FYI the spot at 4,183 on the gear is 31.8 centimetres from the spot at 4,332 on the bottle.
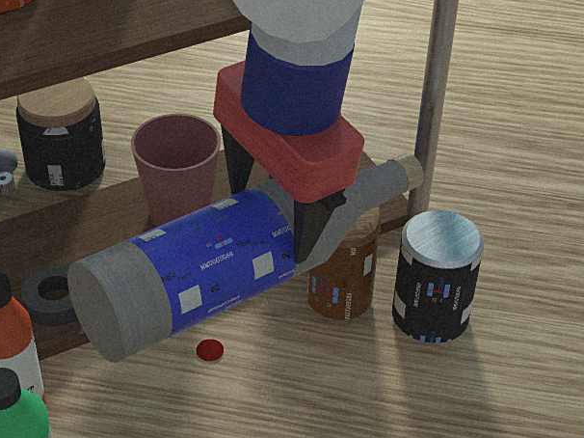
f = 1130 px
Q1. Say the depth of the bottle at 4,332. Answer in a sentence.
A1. The depth is 91.3 centimetres.

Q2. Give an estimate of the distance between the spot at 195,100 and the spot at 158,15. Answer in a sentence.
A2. It comes to 43.5 centimetres.

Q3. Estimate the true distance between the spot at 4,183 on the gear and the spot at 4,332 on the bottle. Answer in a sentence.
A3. You said it's 31.8 centimetres.

